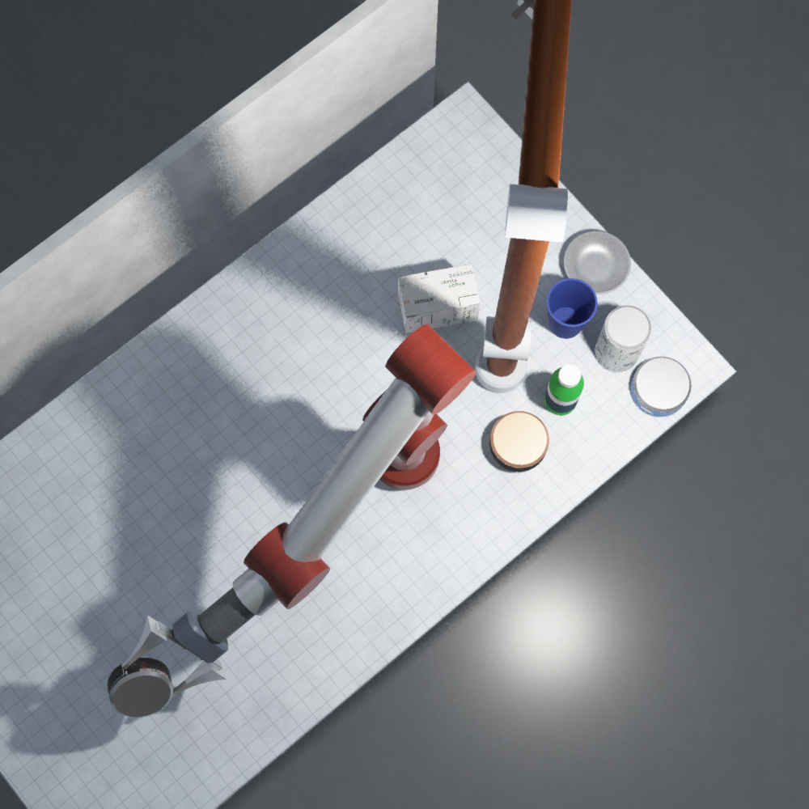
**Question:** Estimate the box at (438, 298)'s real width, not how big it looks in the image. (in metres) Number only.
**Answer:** 0.11

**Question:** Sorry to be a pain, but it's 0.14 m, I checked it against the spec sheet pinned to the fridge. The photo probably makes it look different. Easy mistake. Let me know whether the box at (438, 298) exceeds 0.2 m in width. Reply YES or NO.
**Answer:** NO

